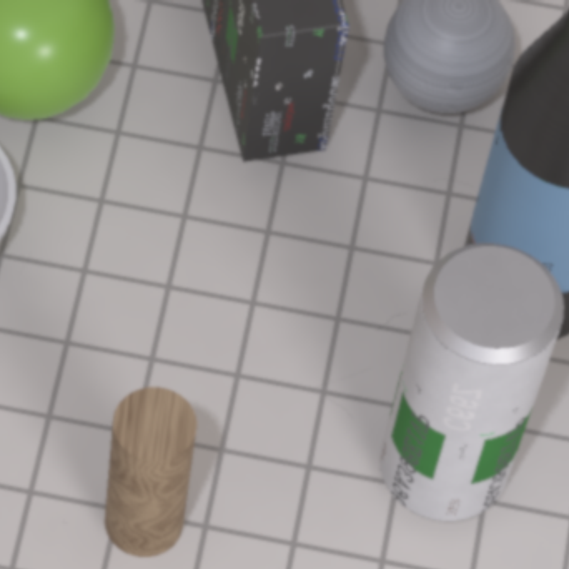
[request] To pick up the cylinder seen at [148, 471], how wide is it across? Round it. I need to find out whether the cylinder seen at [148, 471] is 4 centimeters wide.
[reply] 3 centimeters.
